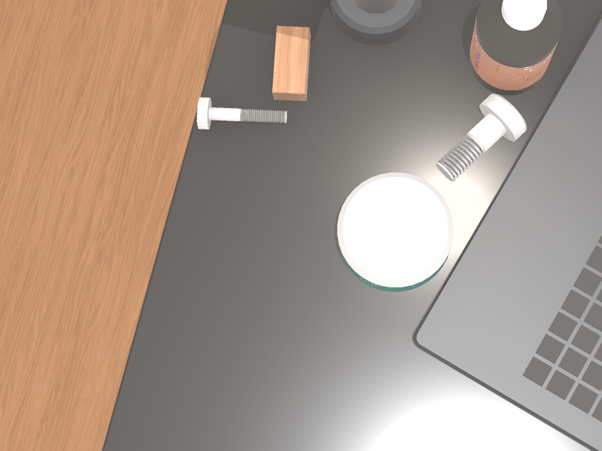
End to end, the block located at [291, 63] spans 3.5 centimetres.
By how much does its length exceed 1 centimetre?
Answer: 2.5 centimetres
